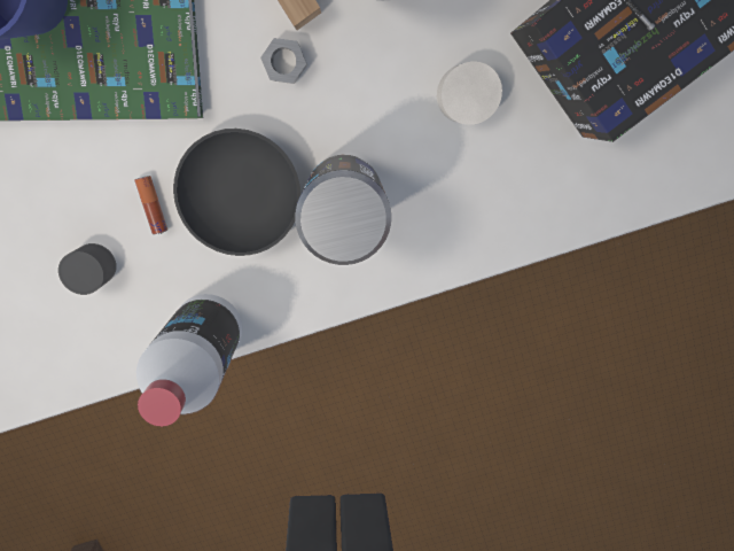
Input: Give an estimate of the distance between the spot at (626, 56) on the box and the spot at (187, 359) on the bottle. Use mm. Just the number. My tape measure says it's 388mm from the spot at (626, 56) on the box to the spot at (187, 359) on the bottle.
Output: 388
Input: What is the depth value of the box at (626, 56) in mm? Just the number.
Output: 424
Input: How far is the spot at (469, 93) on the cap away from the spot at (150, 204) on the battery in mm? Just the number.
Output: 282
